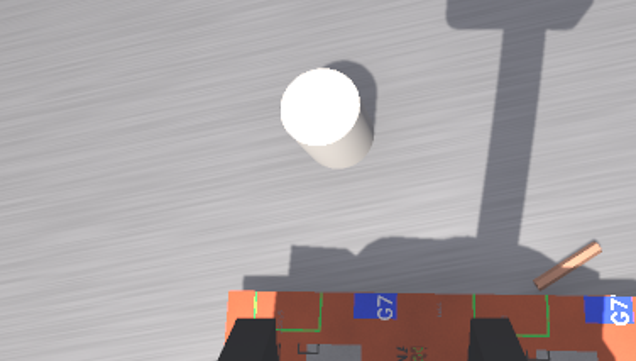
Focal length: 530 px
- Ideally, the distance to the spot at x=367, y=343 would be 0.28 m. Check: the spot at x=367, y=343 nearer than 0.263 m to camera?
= yes
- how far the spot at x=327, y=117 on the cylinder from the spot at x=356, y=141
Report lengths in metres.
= 0.018
